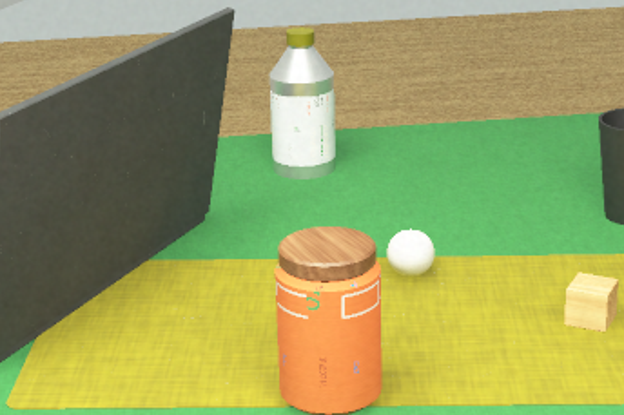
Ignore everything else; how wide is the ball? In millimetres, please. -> 42 mm
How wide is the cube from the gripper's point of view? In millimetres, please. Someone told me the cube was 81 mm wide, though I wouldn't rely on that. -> 39 mm
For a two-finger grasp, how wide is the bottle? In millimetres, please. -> 66 mm
